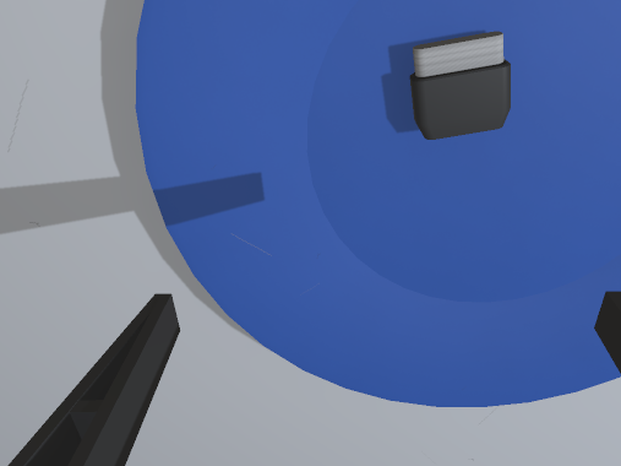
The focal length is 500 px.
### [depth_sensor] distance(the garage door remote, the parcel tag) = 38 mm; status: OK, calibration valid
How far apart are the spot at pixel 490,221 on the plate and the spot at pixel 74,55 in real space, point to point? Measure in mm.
163 mm

